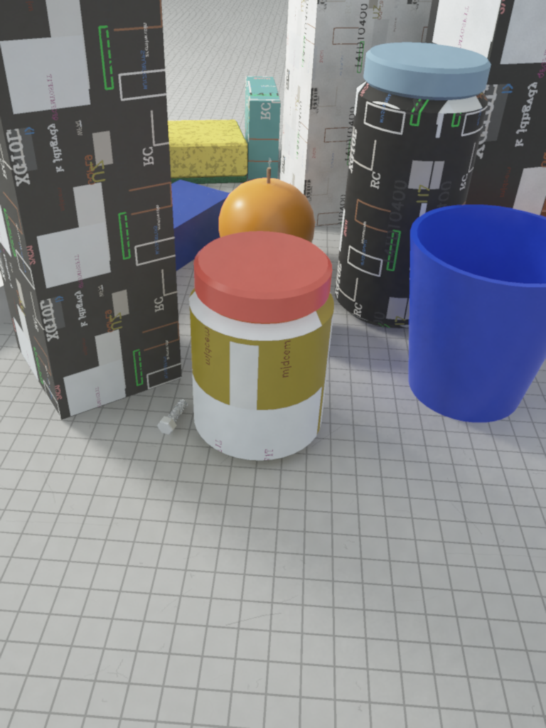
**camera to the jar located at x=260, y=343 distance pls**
270 mm

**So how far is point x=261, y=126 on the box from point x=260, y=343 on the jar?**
370 mm

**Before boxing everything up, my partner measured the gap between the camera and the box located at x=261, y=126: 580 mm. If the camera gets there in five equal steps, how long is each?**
116 mm

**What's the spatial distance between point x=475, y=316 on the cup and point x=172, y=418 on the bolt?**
154 mm

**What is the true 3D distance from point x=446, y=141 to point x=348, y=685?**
261 mm

